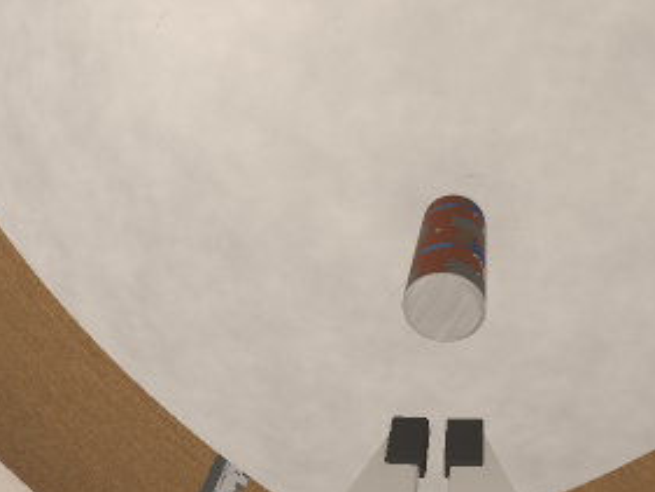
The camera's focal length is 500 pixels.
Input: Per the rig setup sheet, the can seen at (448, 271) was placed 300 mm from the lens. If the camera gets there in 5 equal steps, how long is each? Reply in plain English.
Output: That would be 60 mm.
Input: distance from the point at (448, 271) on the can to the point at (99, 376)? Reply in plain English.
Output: 2363 mm
